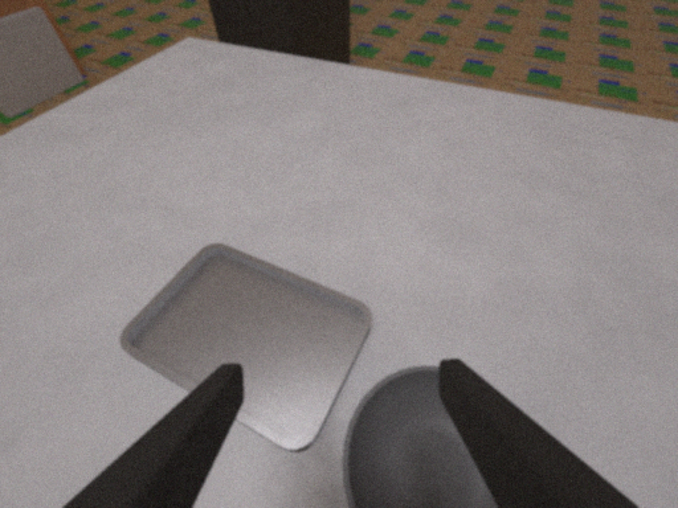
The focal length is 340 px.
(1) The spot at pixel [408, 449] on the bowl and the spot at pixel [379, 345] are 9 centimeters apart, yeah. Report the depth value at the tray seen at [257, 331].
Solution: 34 centimeters.
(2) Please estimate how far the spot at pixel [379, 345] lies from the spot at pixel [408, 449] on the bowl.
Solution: 9 centimeters.
